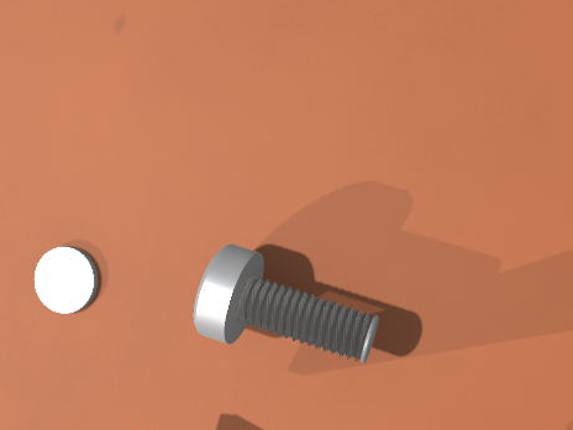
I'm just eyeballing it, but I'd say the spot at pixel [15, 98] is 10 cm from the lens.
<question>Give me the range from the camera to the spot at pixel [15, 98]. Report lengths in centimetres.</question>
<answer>19 cm</answer>
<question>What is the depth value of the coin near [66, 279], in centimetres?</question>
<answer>19 cm</answer>
